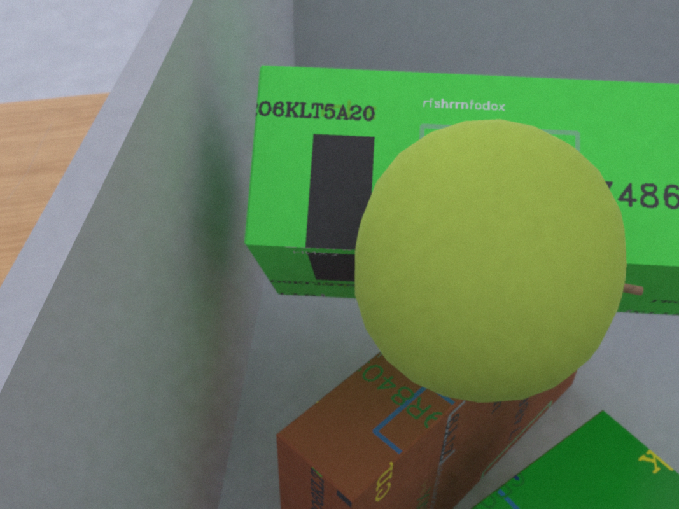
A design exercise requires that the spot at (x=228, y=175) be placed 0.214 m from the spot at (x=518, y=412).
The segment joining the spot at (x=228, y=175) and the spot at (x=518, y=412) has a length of 0.171 m.
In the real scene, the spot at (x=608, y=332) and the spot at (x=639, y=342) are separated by 0.018 m, point to point.
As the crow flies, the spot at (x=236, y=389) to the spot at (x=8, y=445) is 0.25 m.
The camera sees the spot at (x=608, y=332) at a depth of 0.438 m.
